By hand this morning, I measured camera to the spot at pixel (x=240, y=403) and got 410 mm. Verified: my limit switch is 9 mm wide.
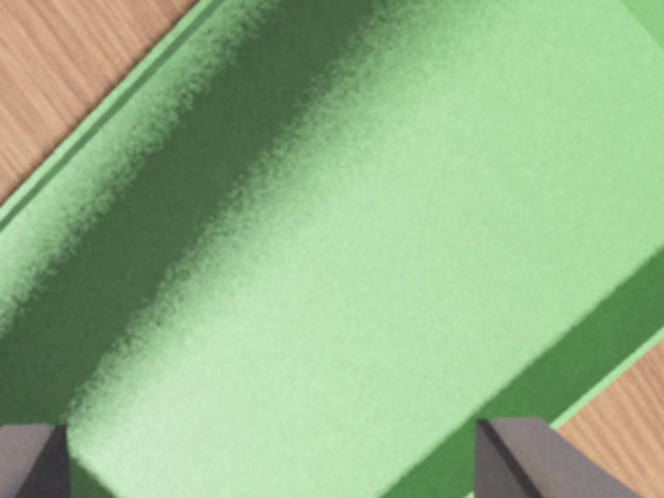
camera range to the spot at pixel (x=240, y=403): 410 mm
